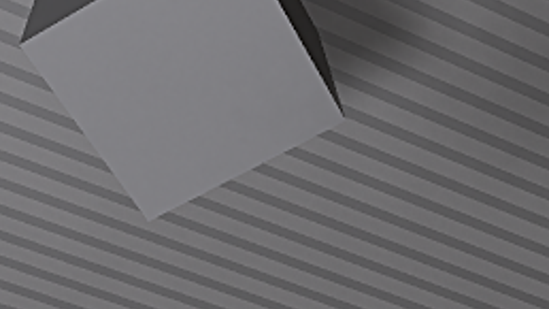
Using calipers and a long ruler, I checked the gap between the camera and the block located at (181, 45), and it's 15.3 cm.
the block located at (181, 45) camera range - 15.3 cm.
